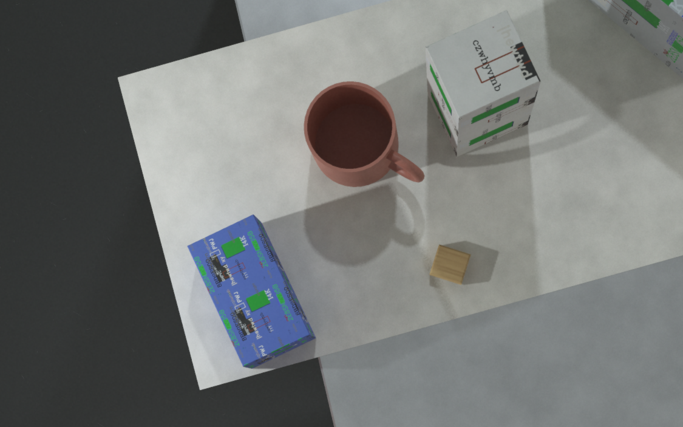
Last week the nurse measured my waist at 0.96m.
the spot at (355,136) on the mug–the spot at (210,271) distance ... 0.2m
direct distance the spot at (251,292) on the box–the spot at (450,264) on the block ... 0.19m
